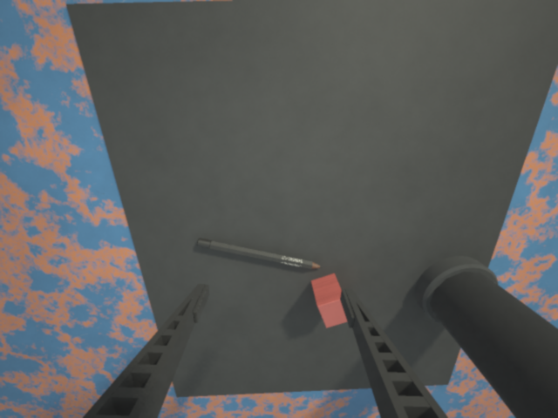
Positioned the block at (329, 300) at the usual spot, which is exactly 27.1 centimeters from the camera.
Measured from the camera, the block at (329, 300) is 27.1 centimeters away.
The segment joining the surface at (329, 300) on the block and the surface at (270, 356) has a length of 17 centimeters.
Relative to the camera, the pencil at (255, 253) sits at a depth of 28.5 centimeters.
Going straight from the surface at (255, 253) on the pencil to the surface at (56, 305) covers 29.1 centimeters.
